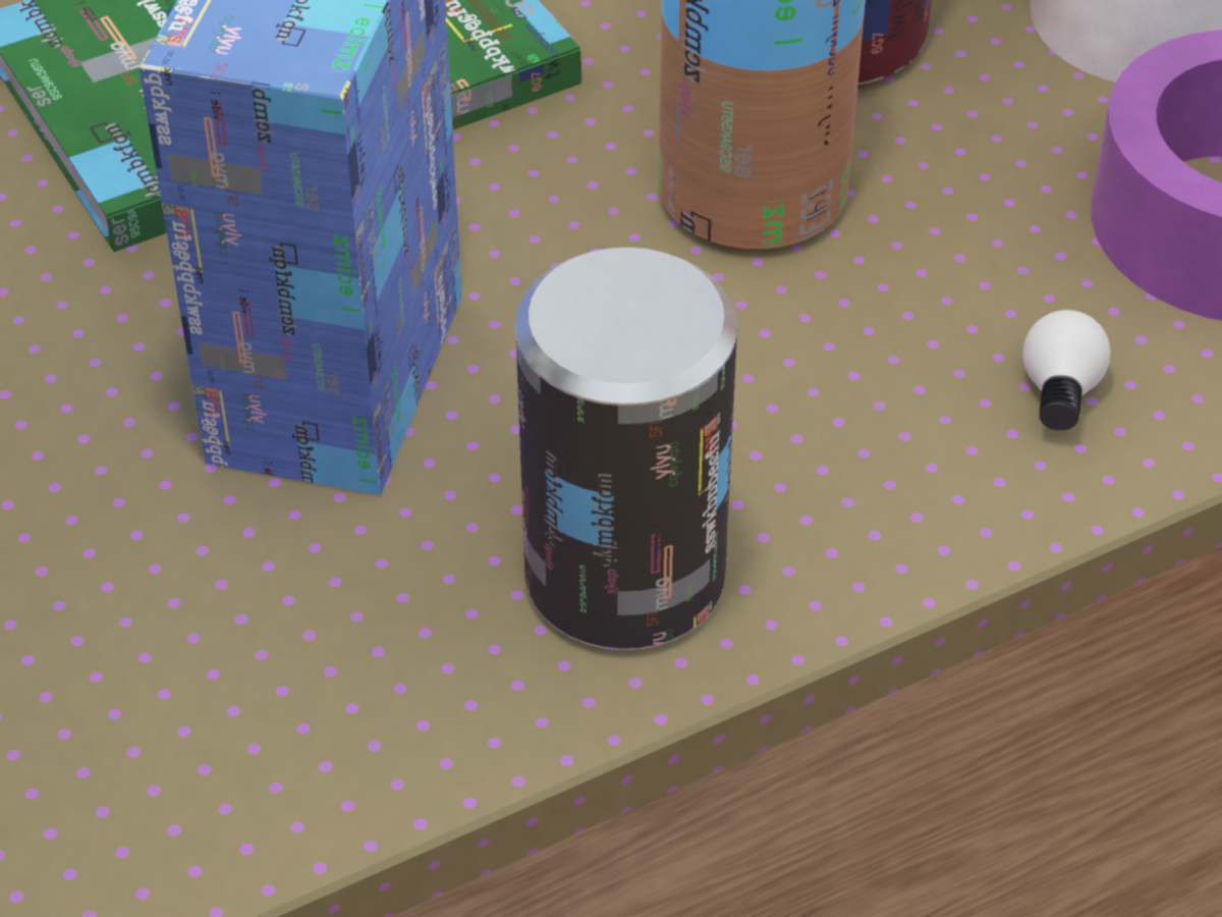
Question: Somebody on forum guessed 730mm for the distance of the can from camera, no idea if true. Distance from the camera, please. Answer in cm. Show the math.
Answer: Physical size ≈ 6.4 cm
Edges: (520, 448), (730, 448)
Size in pixels = 730 - 520 = 210 px
Focal length ≈ 2620 px
Depth = focal length * physical size / size in pixels = 2620 * 6.4 / 210 = 79.8 cm
